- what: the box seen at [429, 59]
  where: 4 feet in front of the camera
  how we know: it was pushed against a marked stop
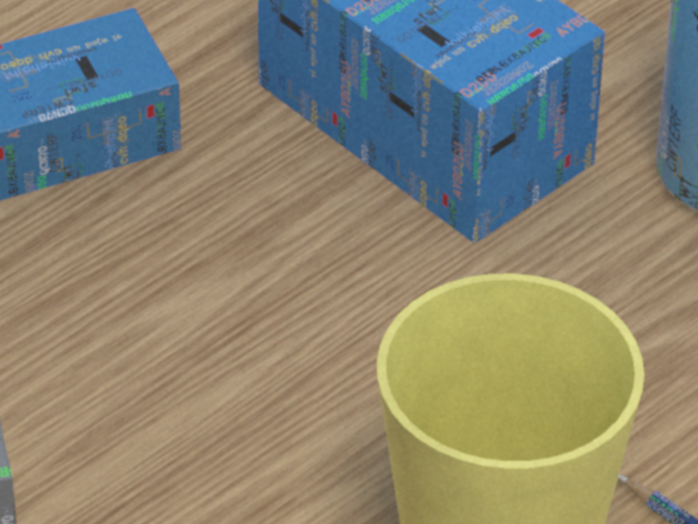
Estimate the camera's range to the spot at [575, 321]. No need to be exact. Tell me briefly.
Seen from the camera, the spot at [575, 321] lies at a depth of 4 feet.
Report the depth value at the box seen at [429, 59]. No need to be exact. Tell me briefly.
The box seen at [429, 59] sits 4 feet from the camera.
